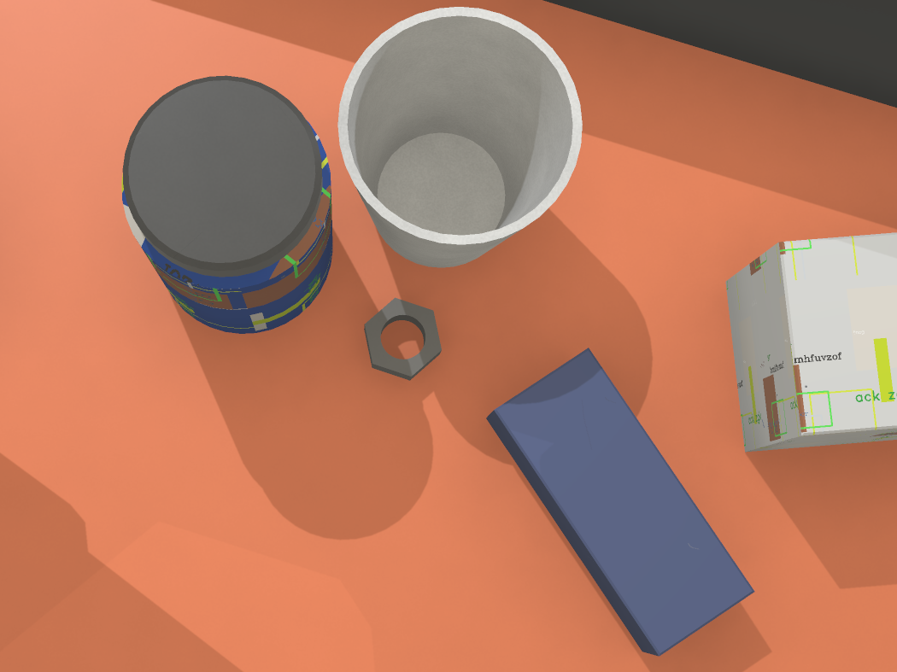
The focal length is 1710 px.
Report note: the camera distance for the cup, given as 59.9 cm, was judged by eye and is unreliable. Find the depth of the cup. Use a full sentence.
The cup is at a depth of 64 cm.
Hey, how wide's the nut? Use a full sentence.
The nut measures 2.9 cm across.
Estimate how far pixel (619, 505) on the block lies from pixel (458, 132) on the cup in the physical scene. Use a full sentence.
The distance from pixel (458, 132) on the cup to pixel (619, 505) on the block is 15.2 cm.
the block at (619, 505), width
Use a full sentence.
The physical width of the block at (619, 505) comes out to 4.3 cm.
